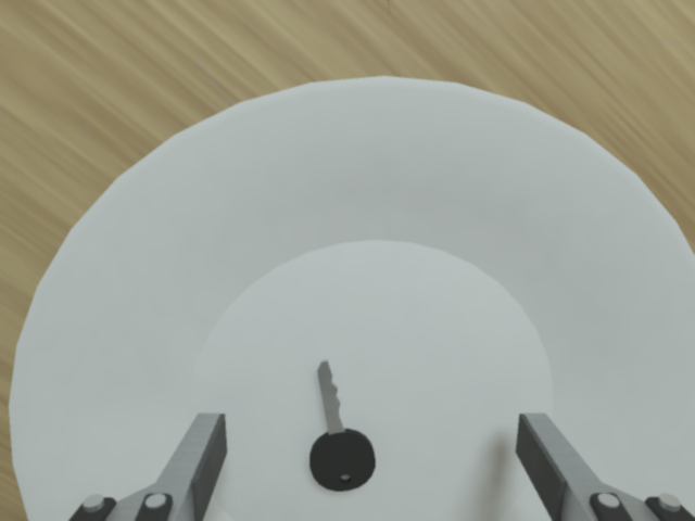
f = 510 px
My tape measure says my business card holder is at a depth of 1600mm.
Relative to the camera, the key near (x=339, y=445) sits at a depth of 183mm.
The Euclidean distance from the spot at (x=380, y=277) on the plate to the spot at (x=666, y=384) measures 104mm.
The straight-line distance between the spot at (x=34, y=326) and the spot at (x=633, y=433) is 202mm.
